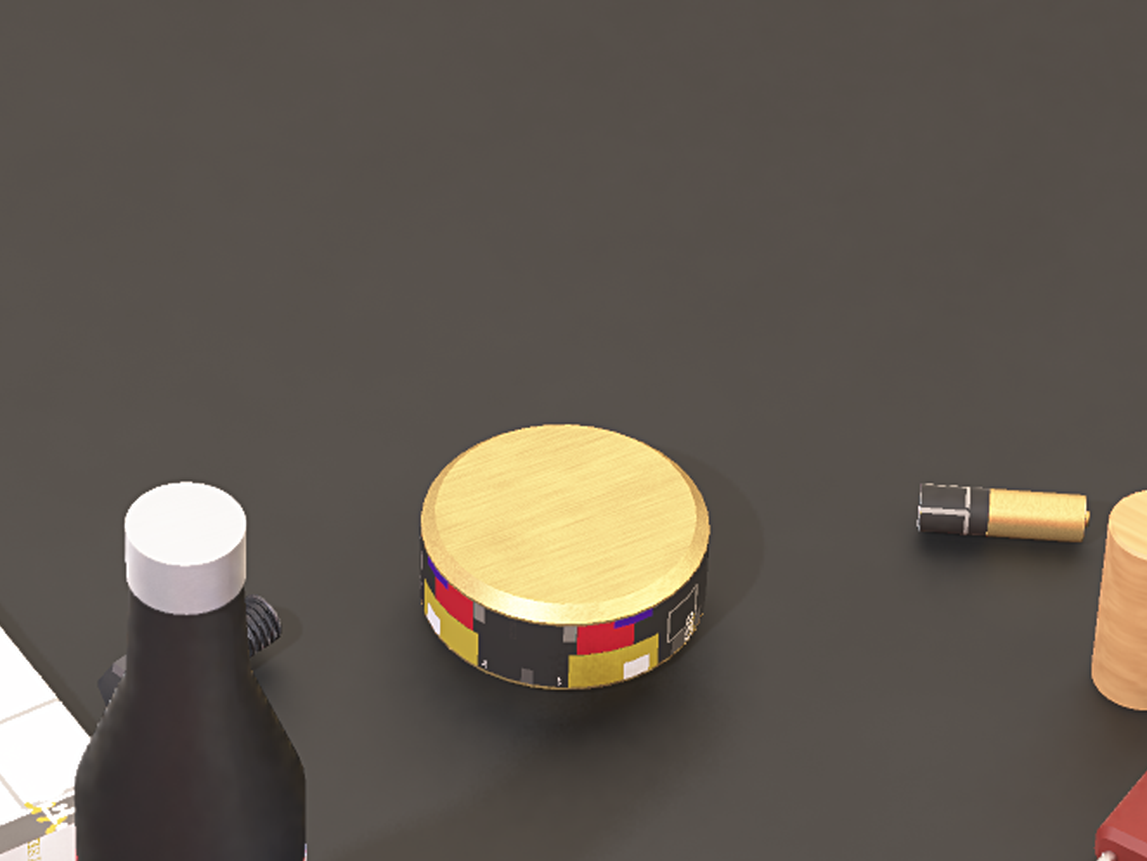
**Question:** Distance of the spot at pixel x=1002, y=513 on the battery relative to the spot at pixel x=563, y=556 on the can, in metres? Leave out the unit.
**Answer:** 0.14

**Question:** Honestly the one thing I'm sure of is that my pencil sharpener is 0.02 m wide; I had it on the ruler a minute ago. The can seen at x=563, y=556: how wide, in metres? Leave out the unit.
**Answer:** 0.08

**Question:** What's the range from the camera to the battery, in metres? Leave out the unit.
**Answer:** 1.96

